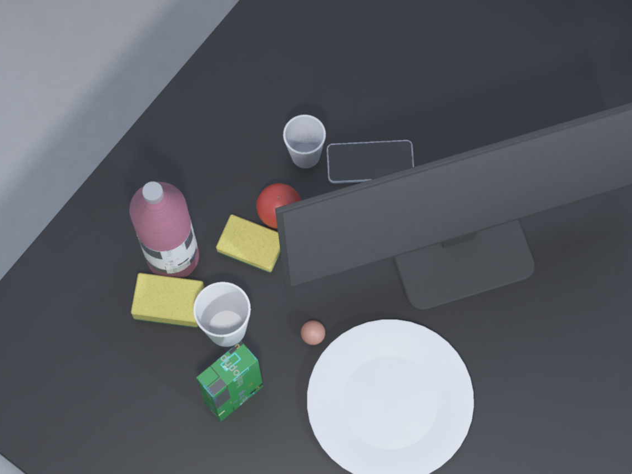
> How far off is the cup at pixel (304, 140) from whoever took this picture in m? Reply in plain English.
The distance between the lens and the cup at pixel (304, 140) is 2.92 m.
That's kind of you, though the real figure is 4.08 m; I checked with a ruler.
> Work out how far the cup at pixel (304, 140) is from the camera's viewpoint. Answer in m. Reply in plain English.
The scene depth at the cup at pixel (304, 140) is 4.08 m.
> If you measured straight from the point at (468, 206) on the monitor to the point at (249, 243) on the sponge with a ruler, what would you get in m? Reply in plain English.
Straight-line distance, the point at (468, 206) on the monitor to the point at (249, 243) on the sponge: 0.56 m.
